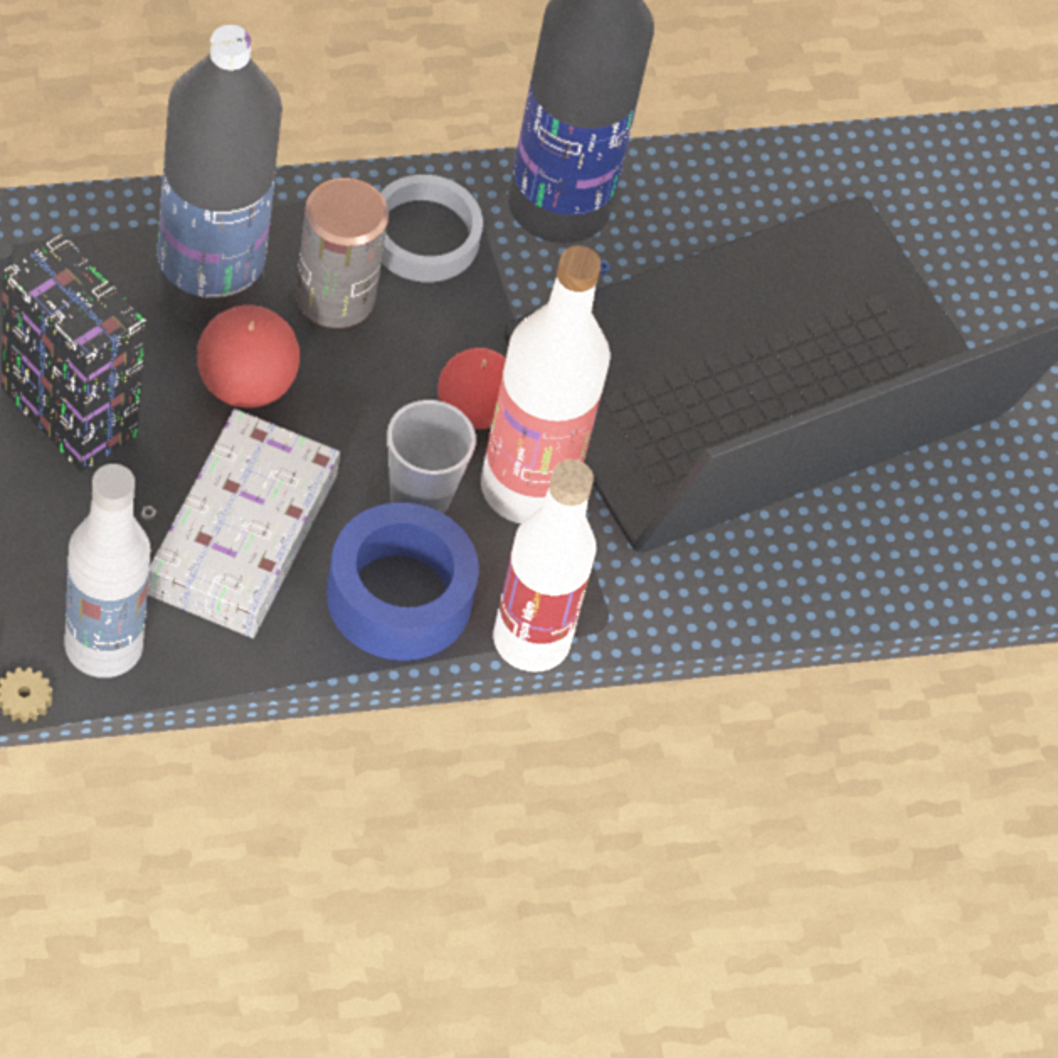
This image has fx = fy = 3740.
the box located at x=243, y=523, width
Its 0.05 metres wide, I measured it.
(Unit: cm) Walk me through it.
Actual span = 5.0 cm, as given
Answer: 5.0 cm
